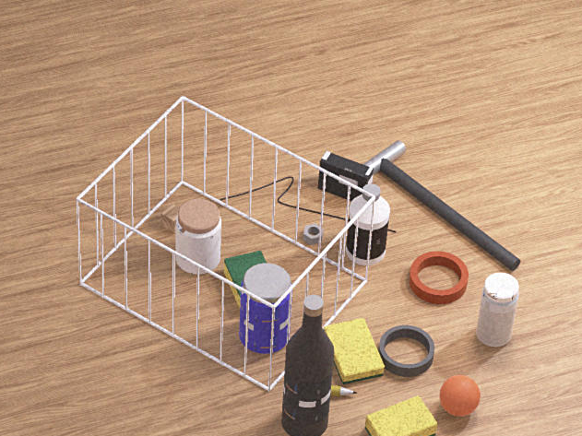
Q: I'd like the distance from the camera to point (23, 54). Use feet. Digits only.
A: 14
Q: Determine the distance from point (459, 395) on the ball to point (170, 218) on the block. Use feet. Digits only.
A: 2
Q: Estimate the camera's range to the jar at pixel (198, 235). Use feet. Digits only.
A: 13
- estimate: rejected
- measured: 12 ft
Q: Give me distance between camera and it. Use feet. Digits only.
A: 12
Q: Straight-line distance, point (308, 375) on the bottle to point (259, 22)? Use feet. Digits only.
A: 3
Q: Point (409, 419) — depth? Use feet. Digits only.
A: 12
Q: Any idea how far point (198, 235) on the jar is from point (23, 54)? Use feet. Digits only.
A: 2
